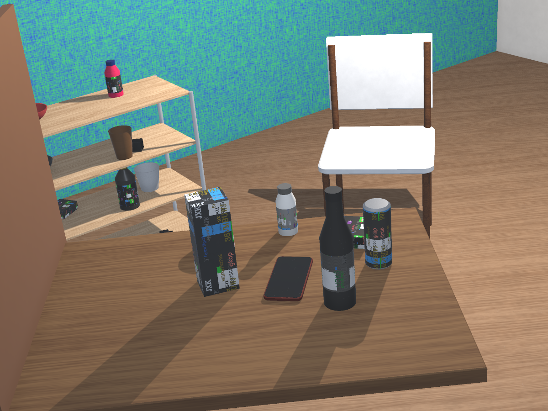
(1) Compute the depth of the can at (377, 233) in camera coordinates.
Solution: About 5.4 feet.
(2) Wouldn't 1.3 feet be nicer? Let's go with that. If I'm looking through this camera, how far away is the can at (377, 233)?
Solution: About 5.4 feet.
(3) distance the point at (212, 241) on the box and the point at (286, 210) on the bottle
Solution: About 0.8 feet.
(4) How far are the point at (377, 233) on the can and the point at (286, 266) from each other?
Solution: About 0.6 feet.
